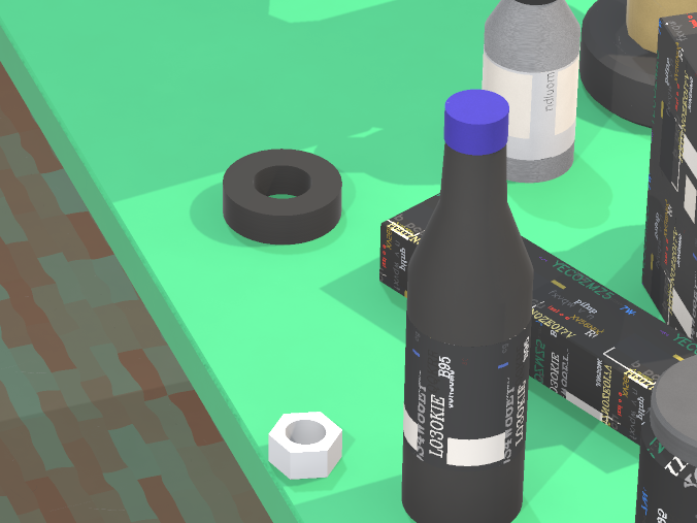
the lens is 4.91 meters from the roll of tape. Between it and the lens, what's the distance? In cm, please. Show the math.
Depth ~ 491.0 cm (from the question)
Answer: 491.0 cm
